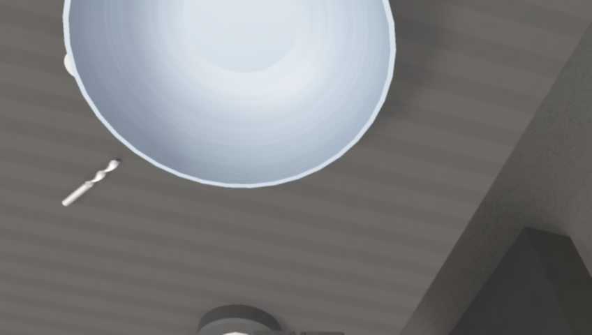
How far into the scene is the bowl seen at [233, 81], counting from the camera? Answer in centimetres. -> 40.7 cm
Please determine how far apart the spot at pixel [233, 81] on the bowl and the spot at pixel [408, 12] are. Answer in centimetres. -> 13.3 cm
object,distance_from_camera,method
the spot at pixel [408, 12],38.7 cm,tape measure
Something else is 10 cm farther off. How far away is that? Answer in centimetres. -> 48.7 cm
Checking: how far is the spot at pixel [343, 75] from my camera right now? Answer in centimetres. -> 39 cm
